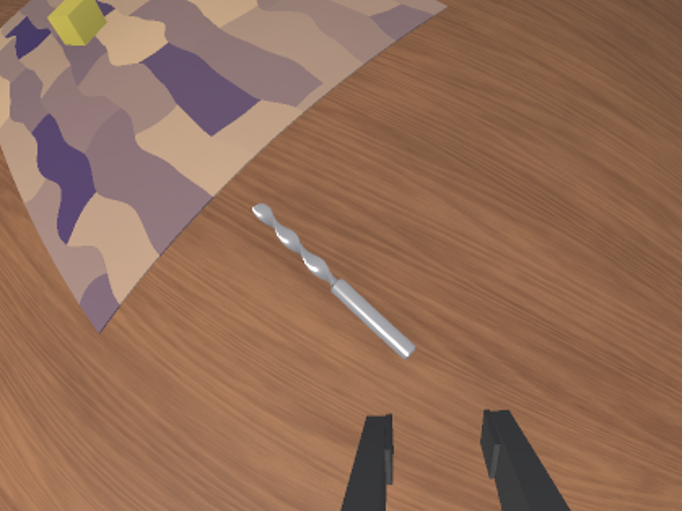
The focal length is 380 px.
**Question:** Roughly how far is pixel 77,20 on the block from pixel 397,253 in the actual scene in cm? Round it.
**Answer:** Looks like 24 cm.

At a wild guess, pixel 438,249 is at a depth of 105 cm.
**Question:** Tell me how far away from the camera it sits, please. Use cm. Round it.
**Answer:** Roughly 13 cm from the viewpoint.

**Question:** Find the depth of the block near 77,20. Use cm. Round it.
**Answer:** 17 cm or so.

